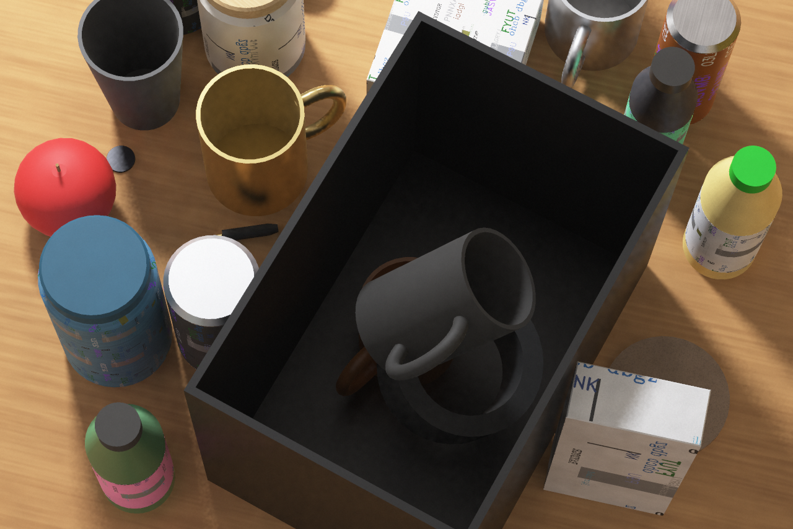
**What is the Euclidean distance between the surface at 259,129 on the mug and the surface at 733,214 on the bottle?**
0.37 m

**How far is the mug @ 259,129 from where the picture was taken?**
1.63 m

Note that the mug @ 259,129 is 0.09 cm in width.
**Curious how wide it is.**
0.09 cm can't be right. It looks like about 0.09 m.

